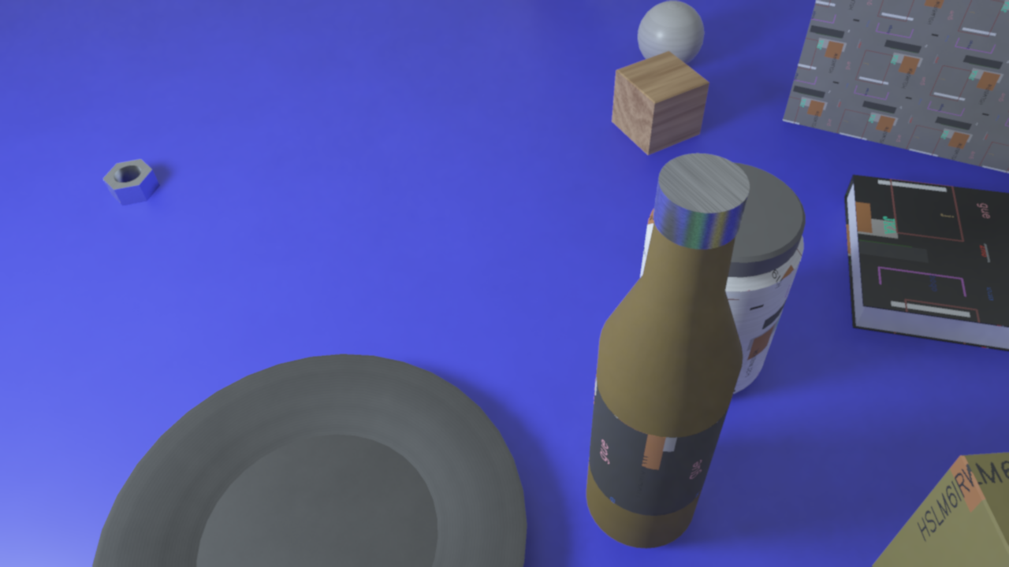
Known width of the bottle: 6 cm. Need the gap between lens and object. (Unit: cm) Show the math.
Real size = 6.0 cm (as stated)
Opposite edges: (599, 344), (741, 357)
Size in pixels = √((741 − 599)² + (357 − 344)²) = 143 px
Focal length ≈ 790 px
Distance from the camera = focal length × real size ÷ size in pixels = 790 × 6.0 ÷ 143 = 33.1 cm
